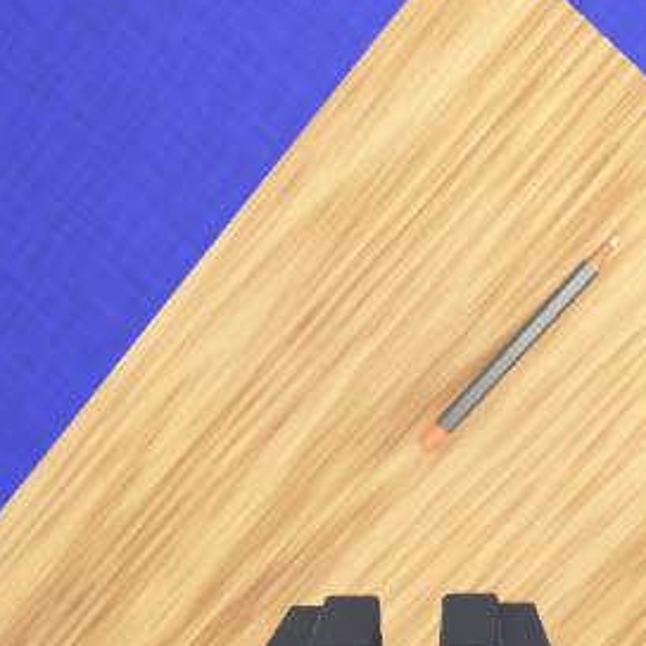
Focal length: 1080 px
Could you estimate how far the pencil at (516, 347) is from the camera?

398mm

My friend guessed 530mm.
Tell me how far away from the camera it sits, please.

398mm

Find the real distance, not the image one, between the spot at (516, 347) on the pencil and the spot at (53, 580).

215mm

